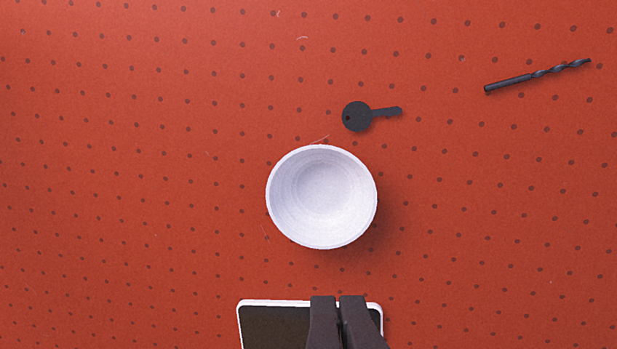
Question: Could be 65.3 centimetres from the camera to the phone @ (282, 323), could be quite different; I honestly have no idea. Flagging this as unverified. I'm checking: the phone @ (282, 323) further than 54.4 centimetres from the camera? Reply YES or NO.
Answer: NO

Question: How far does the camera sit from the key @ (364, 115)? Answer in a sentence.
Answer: The camera is 31.4 centimetres from the key @ (364, 115).

